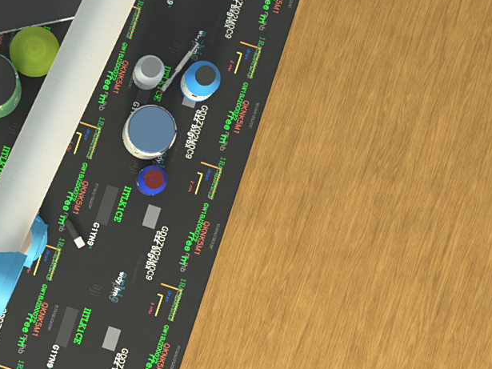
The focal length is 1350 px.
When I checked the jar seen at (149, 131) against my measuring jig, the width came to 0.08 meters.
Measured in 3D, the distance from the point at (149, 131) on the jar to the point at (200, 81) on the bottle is 0.1 meters.
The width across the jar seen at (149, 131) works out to 0.08 meters.
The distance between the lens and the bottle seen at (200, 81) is 1.95 meters.
